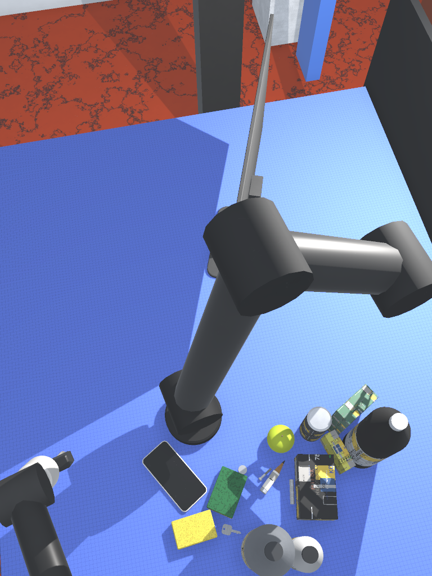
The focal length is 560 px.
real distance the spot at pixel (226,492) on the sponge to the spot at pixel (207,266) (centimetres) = 56.4
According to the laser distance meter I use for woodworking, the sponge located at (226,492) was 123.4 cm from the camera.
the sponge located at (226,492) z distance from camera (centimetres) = 123.4
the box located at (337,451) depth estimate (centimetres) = 122.4
